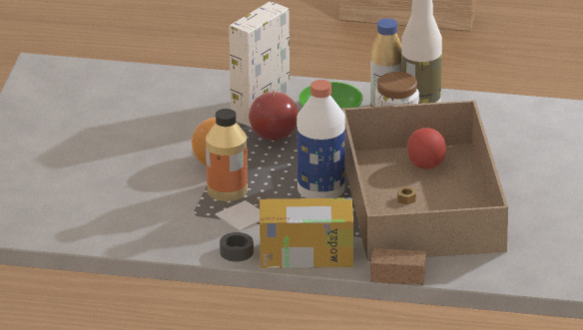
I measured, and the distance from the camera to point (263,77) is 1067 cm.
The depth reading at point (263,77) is 1067 cm.
